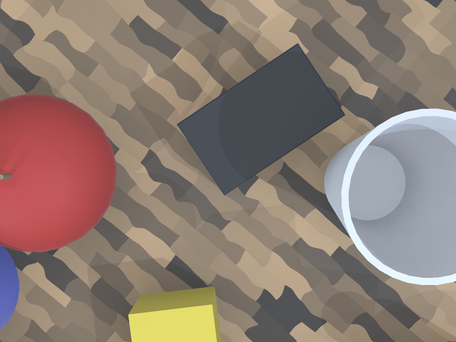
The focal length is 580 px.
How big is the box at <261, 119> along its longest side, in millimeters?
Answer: ~76 mm
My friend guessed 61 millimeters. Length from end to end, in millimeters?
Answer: ~76 mm
